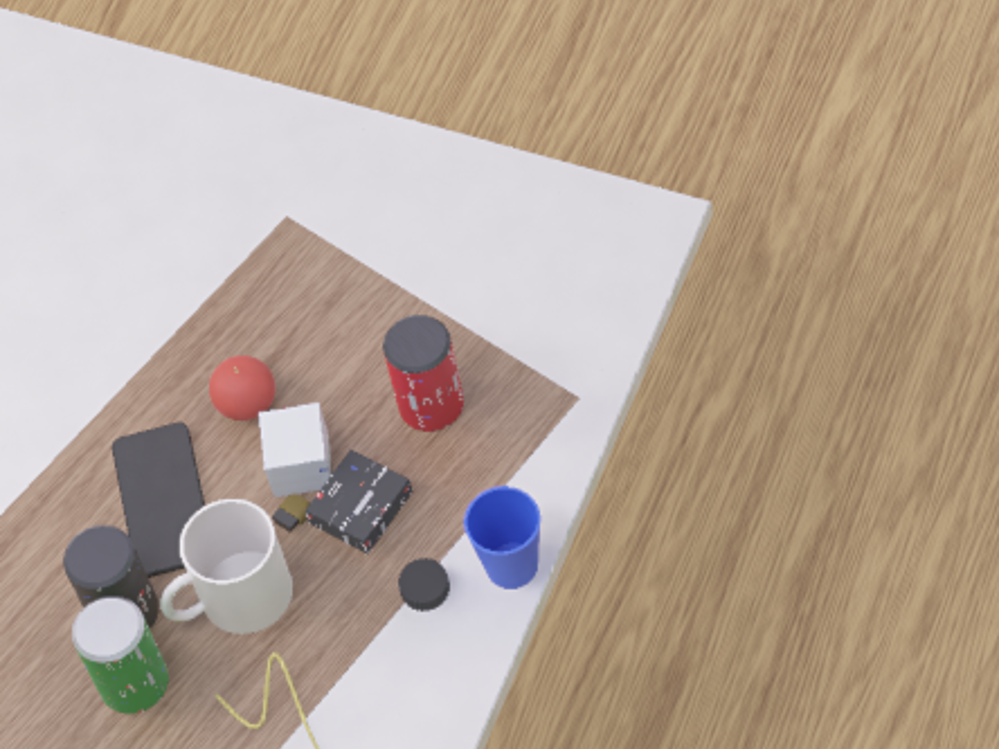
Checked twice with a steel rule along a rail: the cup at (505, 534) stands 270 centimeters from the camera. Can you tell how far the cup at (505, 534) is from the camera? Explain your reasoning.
Distance from the camera ≈ 270.0 cm, as given
There's nothing to calculate: the depth is 270.0 cm.
